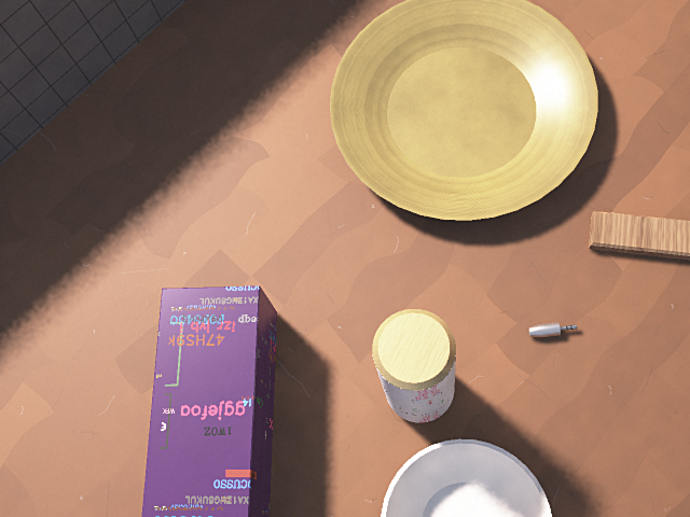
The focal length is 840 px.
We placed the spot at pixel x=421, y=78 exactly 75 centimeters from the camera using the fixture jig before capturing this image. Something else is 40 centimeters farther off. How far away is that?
115 centimeters
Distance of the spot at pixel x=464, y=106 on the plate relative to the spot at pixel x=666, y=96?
17.3 centimeters
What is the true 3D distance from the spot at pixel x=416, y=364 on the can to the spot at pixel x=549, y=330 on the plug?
16.9 centimeters
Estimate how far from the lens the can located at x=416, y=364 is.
52.8 centimeters
